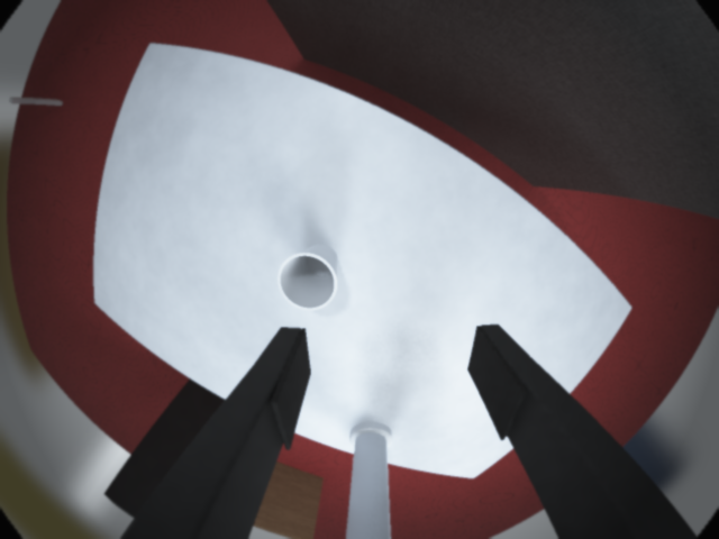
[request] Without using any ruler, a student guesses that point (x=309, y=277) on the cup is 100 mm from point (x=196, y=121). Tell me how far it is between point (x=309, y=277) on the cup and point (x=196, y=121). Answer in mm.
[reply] 309 mm
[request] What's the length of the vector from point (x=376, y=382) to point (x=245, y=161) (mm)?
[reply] 418 mm
